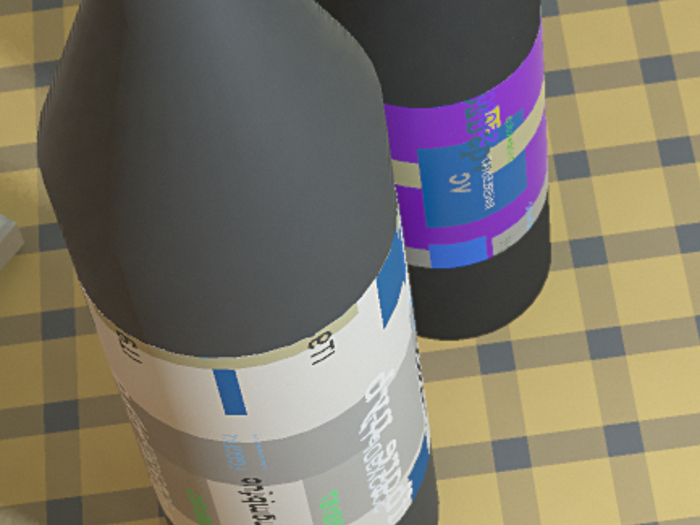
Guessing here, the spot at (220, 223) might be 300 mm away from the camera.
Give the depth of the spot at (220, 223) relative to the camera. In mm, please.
469 mm
